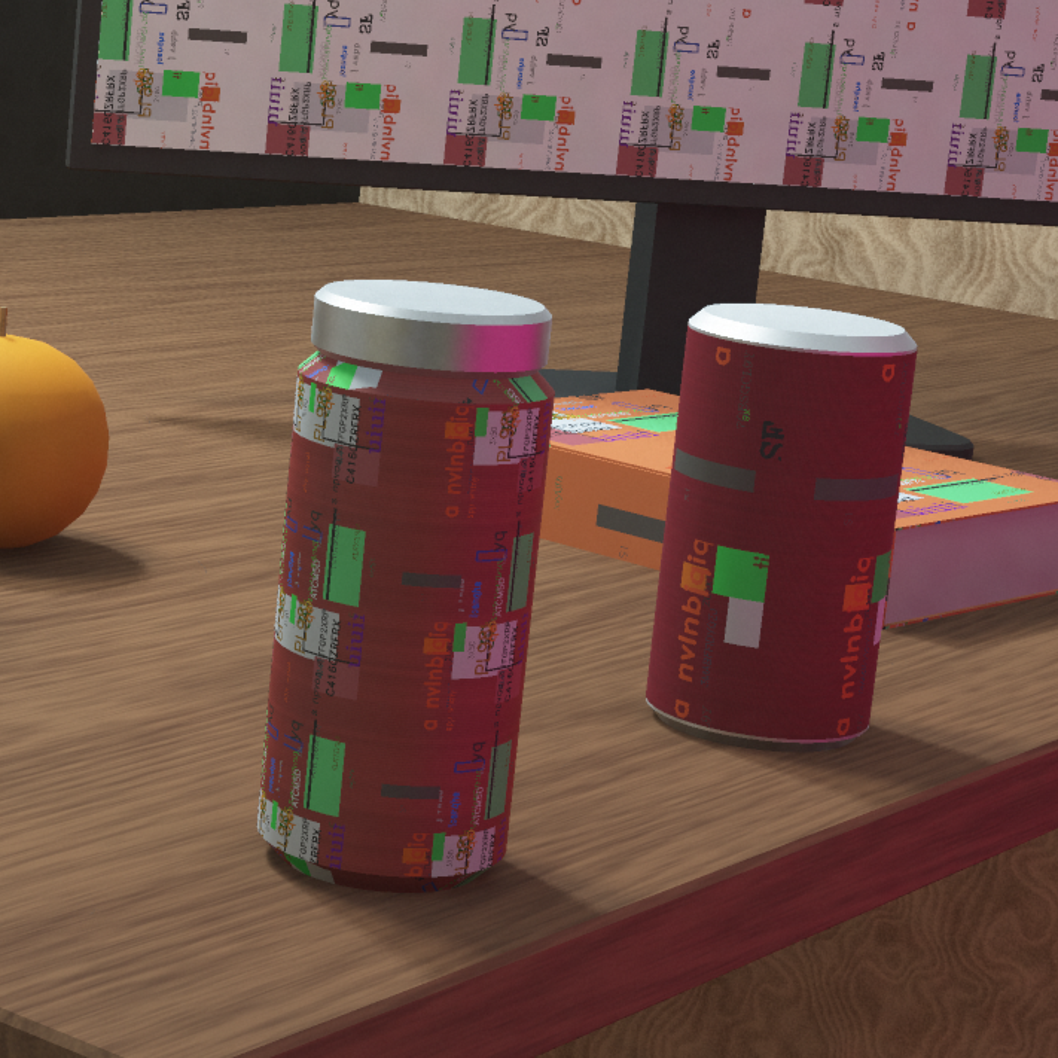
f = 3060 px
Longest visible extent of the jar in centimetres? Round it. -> 15cm
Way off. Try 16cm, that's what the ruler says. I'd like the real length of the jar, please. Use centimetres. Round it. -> 16cm
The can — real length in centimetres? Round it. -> 14cm
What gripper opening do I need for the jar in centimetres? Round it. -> 7cm
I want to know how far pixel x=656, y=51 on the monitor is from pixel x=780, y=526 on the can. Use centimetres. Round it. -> 61cm
